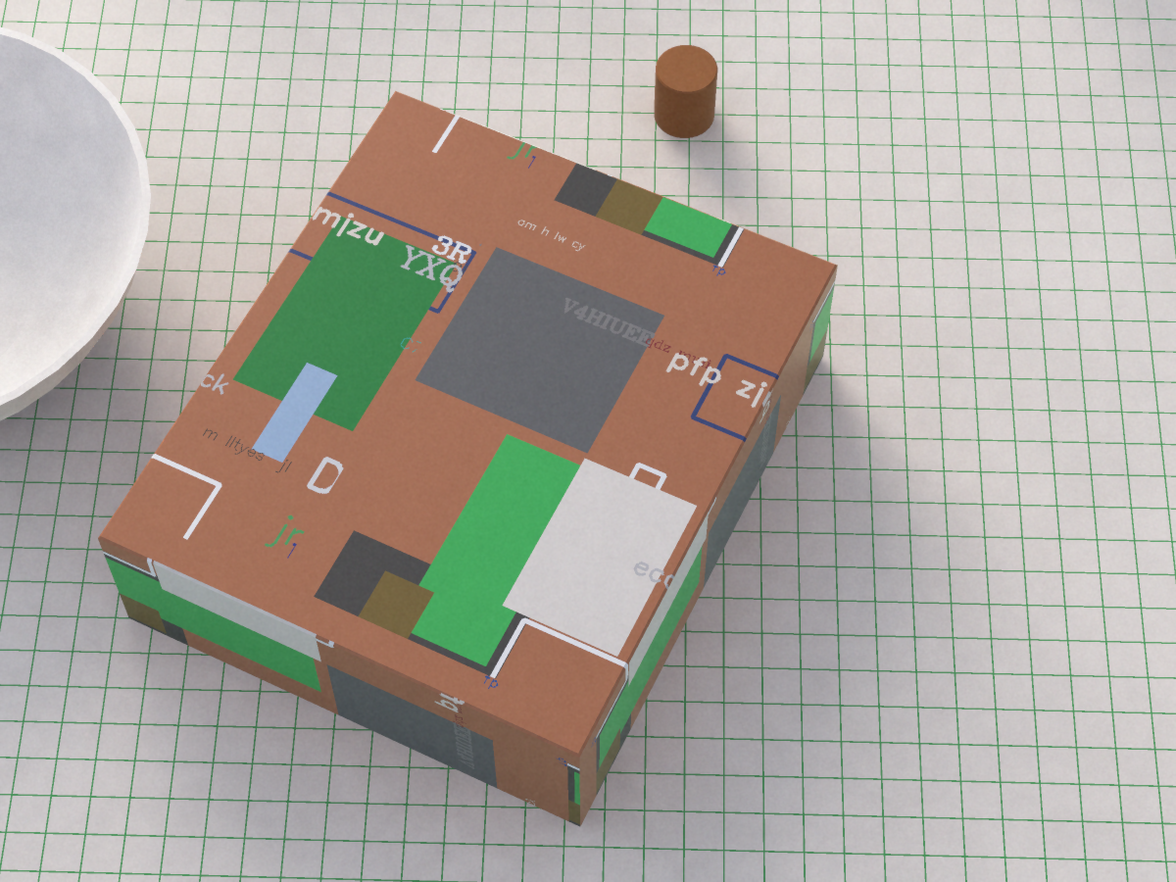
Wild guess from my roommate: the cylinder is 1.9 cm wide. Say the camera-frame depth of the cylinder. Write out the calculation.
Actual size ~ 2.3 cm
Edges: (654, 90), (715, 92)
Size in the image = sqrt((715 - 654)**2 + (92 - 90)**2) = 61 px
Focal length ~ 2370 px
Distance = focal length * actual size / size in the image = 2370 * 2.3 / 61 = 89.4 cm
